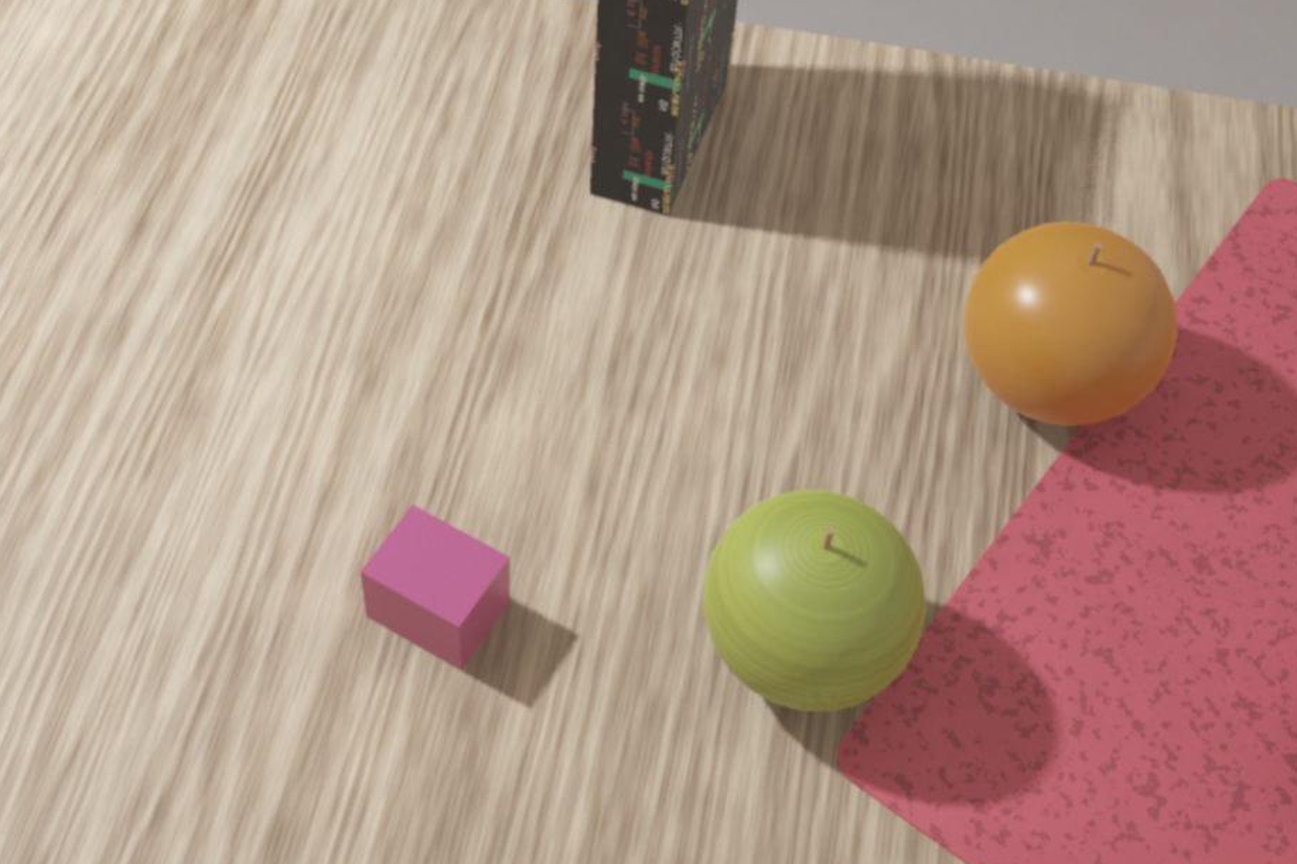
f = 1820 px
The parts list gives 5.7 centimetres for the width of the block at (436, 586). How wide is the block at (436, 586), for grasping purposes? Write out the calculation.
Real span ~ 5.7 cm (as stated)
So the width is 5.7 cm.
